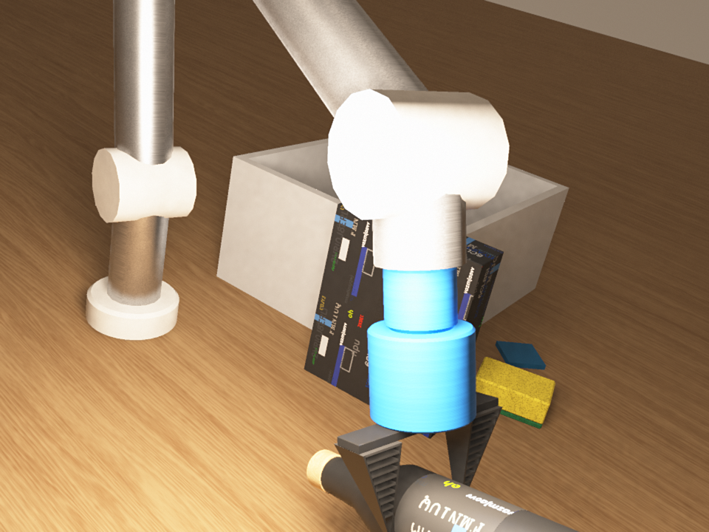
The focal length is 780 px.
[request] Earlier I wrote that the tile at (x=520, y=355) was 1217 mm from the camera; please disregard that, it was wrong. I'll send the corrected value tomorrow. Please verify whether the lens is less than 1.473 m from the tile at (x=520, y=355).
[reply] yes
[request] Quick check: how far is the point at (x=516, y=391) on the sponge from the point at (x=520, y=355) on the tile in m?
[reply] 0.142 m
